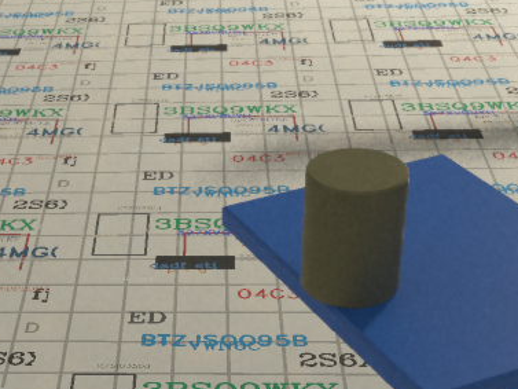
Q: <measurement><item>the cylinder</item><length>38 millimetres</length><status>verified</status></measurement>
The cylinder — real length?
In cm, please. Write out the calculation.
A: Real size ≈ 3.8 cm (from the question)
No estimate is needed, so the answer is 3.8 cm.
